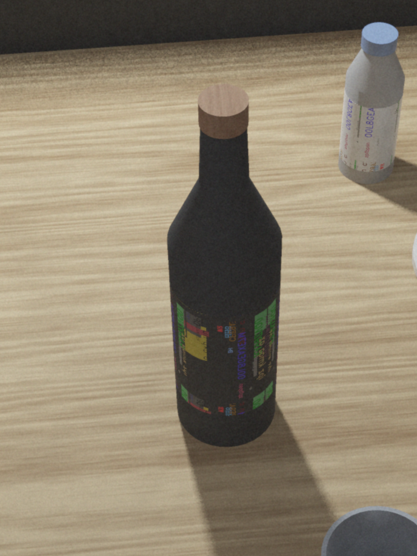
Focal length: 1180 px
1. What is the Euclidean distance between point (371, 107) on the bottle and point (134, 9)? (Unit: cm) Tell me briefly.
Roughly 30.8 cm in a straight line.
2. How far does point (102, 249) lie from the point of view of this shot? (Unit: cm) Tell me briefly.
The depth is 102.8 cm.
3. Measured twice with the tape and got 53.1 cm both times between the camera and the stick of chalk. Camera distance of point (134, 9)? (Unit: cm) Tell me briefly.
Point (134, 9) sits about 119.4 cm away.
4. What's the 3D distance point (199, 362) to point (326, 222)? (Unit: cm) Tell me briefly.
That's roughly 27.5 cm.
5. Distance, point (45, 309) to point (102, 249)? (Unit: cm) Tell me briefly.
That's roughly 8.1 cm.
